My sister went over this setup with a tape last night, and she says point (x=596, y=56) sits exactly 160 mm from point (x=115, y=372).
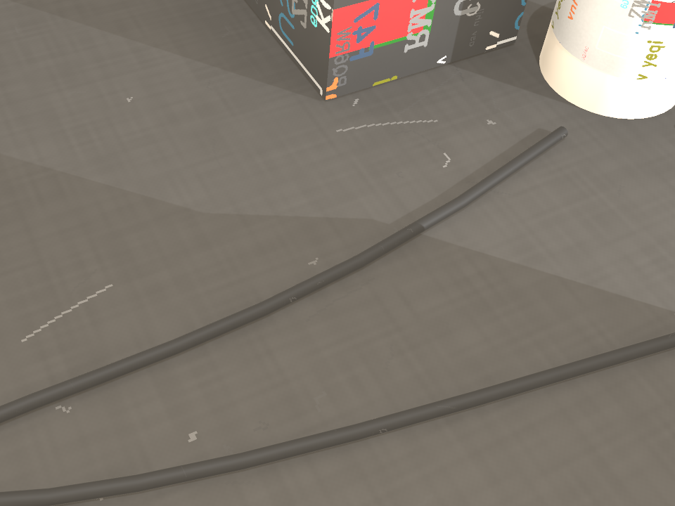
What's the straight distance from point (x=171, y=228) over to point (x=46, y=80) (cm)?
7.1 cm

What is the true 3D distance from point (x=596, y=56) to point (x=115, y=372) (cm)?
16 cm

